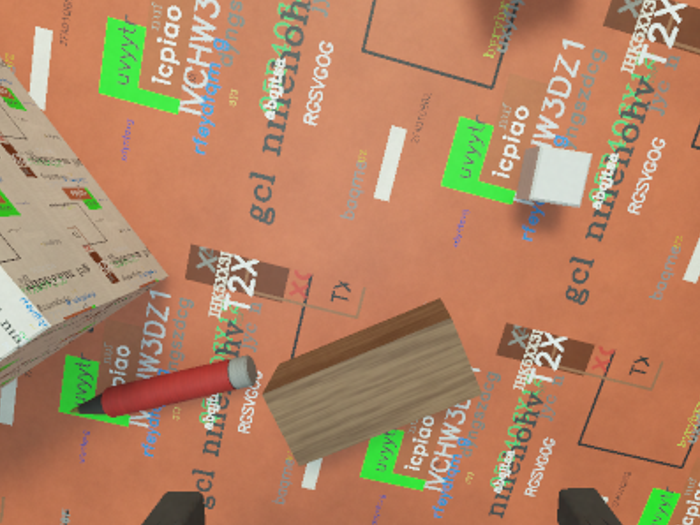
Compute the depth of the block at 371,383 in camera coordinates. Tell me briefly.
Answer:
20.6cm or so.
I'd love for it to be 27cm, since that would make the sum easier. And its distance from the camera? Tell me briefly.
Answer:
I'd say 20.6cm.
